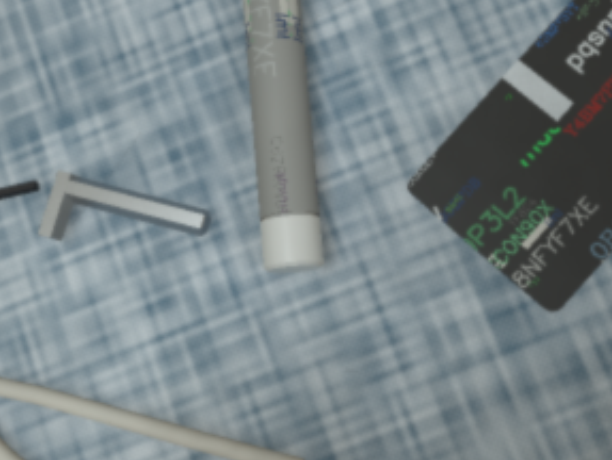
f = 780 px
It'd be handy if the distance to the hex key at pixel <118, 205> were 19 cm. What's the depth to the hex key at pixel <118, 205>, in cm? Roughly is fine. roughly 22 cm
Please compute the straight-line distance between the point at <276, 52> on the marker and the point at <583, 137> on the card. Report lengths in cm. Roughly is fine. roughly 9 cm
